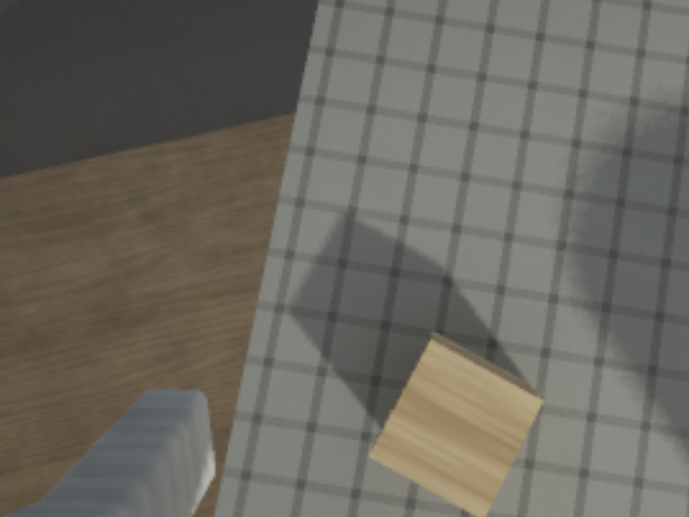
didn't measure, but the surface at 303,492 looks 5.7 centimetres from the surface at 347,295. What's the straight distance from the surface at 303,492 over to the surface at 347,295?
approximately 5.5 centimetres
